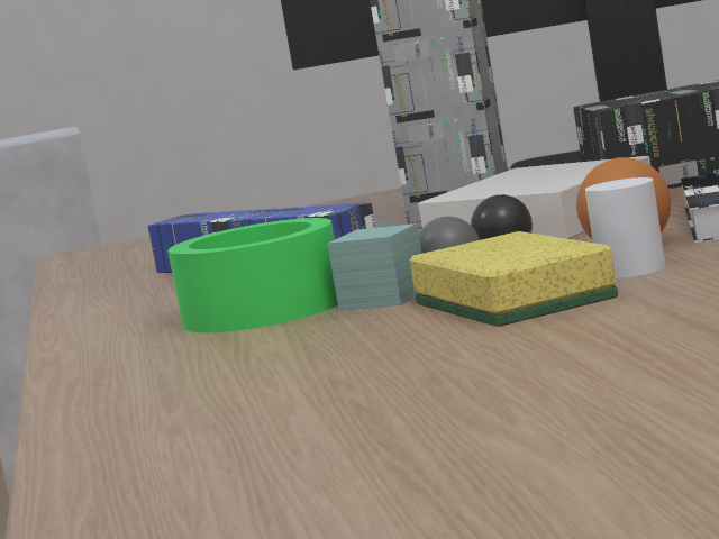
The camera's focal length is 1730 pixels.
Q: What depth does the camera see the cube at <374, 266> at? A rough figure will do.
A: 100 centimetres or so.
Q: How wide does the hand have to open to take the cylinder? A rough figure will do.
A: Close to 4 centimetres.
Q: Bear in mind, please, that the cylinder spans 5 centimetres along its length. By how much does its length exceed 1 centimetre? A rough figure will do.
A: That would be 4 centimetres.
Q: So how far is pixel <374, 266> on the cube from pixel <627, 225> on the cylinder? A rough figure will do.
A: I get 13 centimetres.
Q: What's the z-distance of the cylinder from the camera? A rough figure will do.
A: 87 centimetres from the camera.
